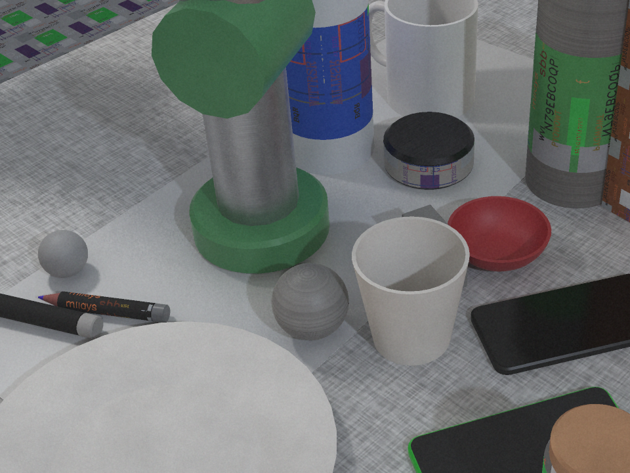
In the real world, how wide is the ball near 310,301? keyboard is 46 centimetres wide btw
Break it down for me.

Distance ≈ 79.4 cm
Edge pixels: (282, 329), (337, 274)
Span in pixels = sqrt((337 - 282)^2 + (329 - 274)^2) = 78 px
Focal length ≈ 1050 px
True span = distance * span in pixels / focal length = 79.4 * 78 / 1050 = 5.9 cm
